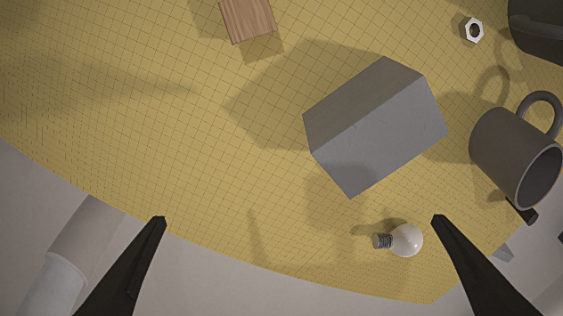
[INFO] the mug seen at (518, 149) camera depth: 158 millimeters
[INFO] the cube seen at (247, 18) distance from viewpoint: 145 millimeters
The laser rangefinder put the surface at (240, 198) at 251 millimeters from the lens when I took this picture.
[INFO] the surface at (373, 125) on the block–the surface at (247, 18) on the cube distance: 98 millimeters
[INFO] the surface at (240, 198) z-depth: 251 millimeters
